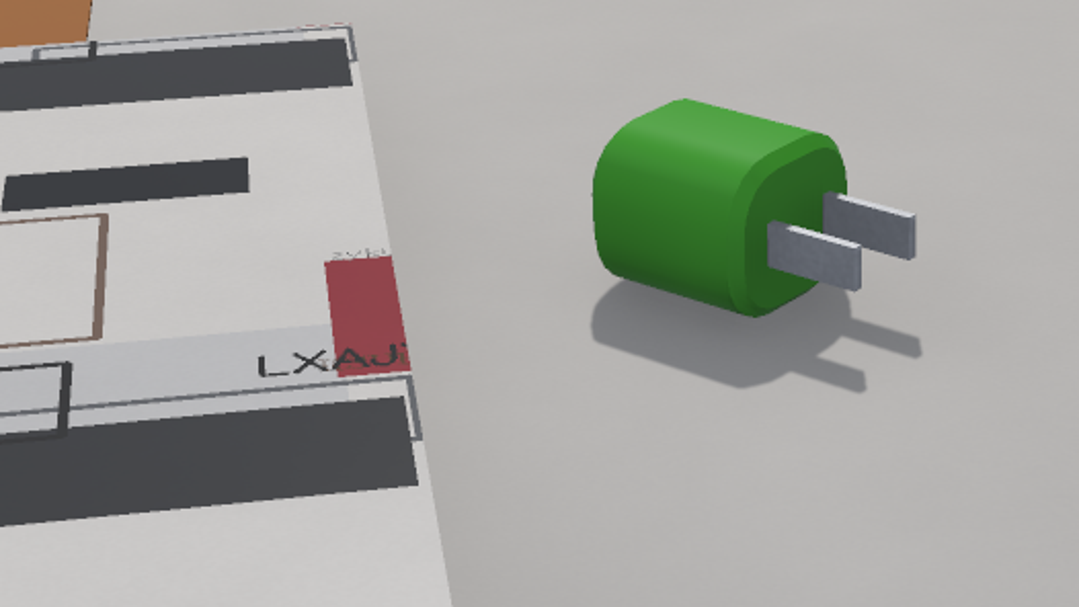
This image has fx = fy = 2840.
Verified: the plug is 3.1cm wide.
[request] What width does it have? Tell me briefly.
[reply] 3.1cm
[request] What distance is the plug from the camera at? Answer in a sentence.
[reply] It's 43.8cm away.
